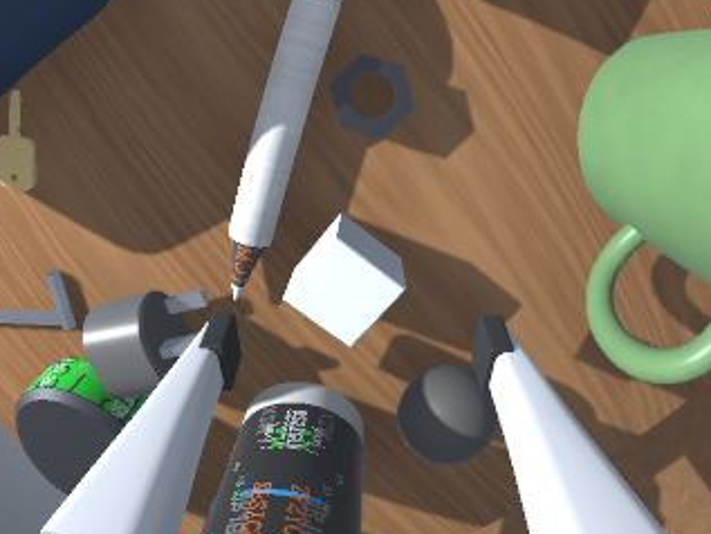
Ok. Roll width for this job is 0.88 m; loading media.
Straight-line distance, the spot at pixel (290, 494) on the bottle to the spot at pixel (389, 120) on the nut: 0.13 m.
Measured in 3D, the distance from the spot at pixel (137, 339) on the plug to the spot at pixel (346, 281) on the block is 0.08 m.
